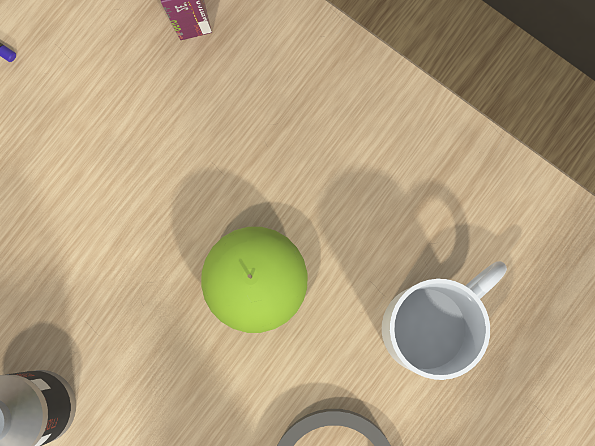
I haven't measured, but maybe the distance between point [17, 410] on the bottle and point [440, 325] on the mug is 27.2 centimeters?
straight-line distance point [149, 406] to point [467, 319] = 25.5 centimeters.
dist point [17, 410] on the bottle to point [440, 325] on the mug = 31.4 centimeters.
